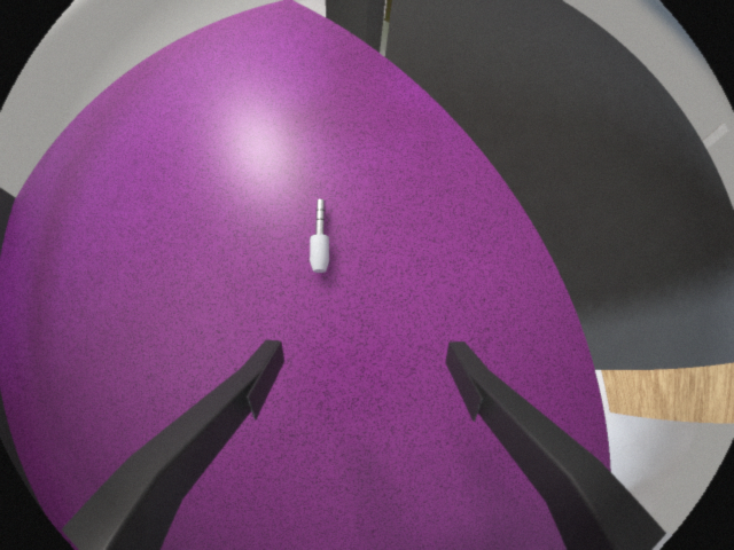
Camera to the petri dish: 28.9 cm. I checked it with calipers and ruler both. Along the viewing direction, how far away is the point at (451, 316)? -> about 16.4 cm
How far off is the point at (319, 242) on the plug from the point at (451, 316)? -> about 10.2 cm
